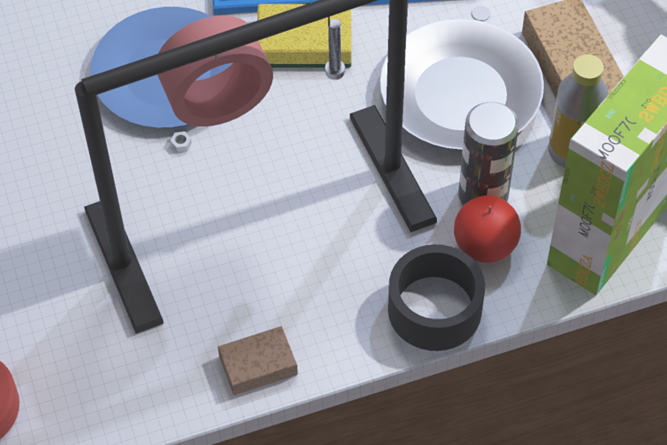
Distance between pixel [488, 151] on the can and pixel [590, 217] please Around 0.12 m.
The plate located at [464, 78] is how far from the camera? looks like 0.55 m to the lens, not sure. Around 1.85 m.
